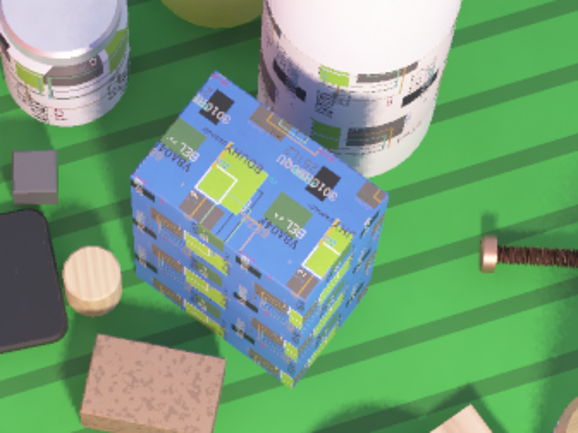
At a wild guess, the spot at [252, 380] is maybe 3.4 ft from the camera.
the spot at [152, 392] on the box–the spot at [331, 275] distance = 0.5 ft
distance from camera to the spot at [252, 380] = 4.6 ft
